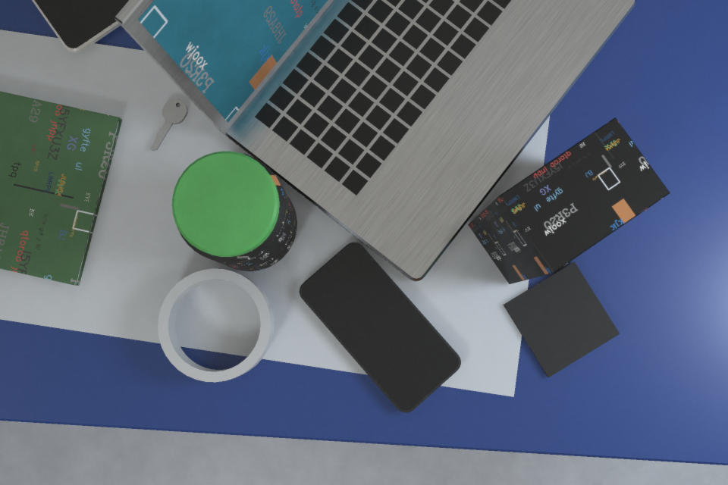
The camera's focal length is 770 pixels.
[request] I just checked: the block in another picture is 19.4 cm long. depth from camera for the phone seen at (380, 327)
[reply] 64.9 cm
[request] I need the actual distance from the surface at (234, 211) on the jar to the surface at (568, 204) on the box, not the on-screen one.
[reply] 22.7 cm
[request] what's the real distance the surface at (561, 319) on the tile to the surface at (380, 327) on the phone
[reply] 15.4 cm
